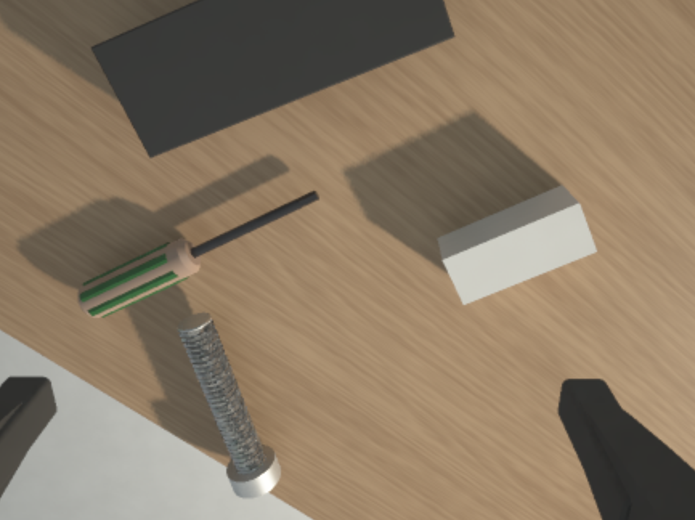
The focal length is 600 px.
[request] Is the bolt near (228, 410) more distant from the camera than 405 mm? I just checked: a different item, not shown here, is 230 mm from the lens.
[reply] No.
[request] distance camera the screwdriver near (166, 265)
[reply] Approximately 314 mm.
